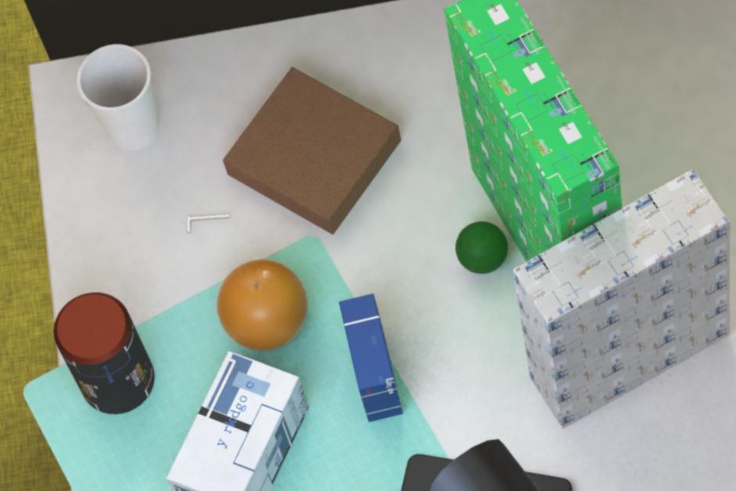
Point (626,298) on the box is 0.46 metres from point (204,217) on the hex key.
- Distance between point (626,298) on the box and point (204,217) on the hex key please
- I get 0.46 metres.
